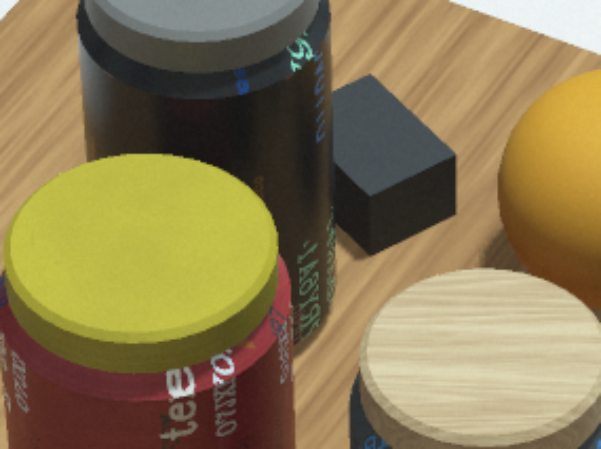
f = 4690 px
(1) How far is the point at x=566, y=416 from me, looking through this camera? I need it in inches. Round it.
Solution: approx. 46 inches
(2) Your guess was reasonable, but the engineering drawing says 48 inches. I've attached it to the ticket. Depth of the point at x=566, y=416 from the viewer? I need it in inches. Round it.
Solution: 48 inches
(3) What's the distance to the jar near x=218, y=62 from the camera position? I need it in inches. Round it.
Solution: approx. 51 inches
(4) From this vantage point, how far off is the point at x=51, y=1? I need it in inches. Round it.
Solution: approx. 60 inches
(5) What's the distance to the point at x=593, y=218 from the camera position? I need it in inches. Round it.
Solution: approx. 54 inches
